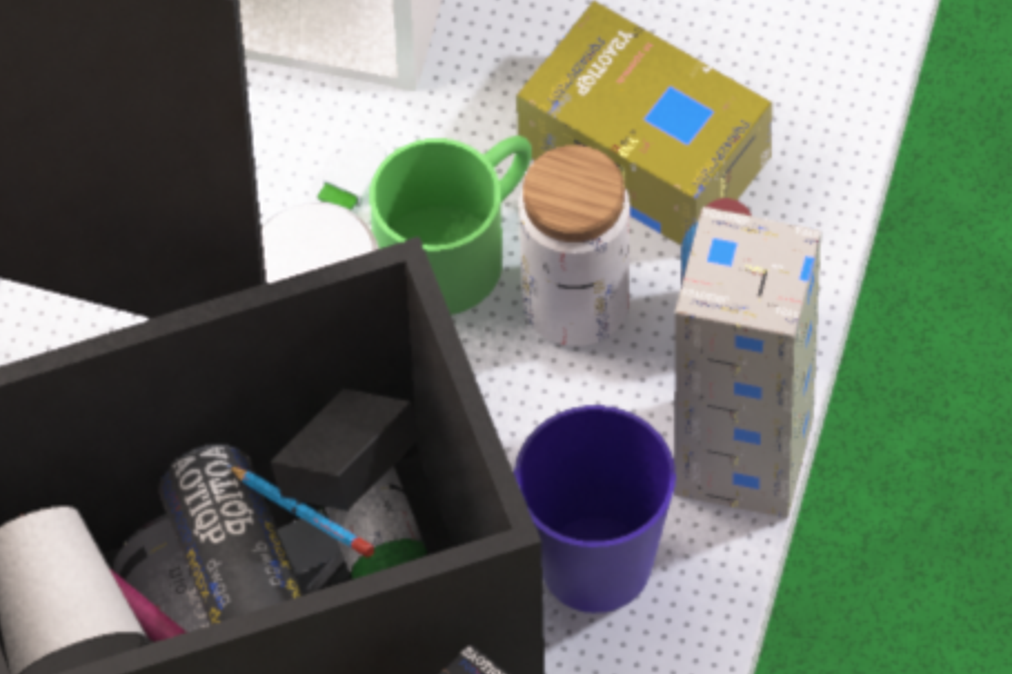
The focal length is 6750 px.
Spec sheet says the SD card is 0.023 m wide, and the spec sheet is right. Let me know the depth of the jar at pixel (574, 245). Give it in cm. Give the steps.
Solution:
Physical size ~ 6.0 cm
Opposite edges: (521, 245), (628, 245)
Size in the image = 628 - 521 = 107 px
Depth = focal length * physical size / size in the image = 6750 * 6.0 / 107 = 378.5 cm
